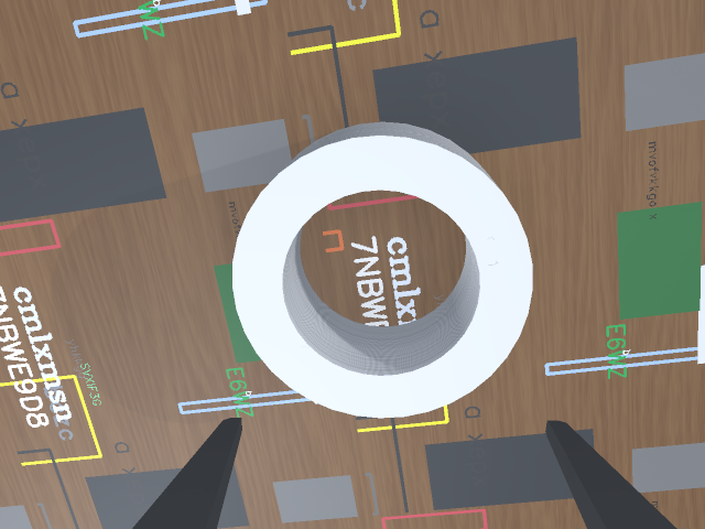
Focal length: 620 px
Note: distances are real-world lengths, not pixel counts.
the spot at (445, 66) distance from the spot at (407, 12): 27 mm
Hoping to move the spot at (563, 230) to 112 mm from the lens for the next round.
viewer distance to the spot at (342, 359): 256 mm
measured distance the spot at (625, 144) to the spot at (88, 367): 274 mm
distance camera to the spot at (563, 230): 276 mm
